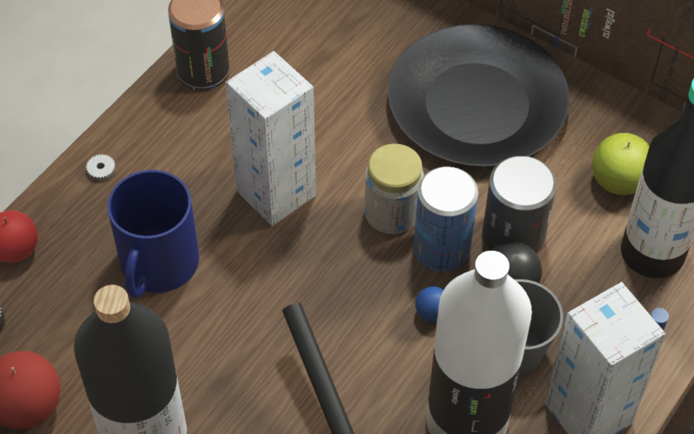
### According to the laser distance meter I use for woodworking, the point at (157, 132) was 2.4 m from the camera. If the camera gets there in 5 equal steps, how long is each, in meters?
0.48 m.

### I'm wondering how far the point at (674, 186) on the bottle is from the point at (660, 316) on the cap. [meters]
0.22 m.

